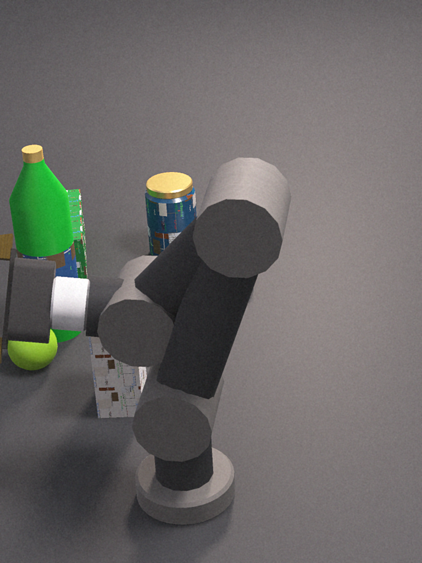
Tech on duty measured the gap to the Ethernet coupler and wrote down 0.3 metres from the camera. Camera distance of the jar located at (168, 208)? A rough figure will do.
approx. 2 metres

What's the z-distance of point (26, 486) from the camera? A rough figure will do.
approx. 1.5 metres

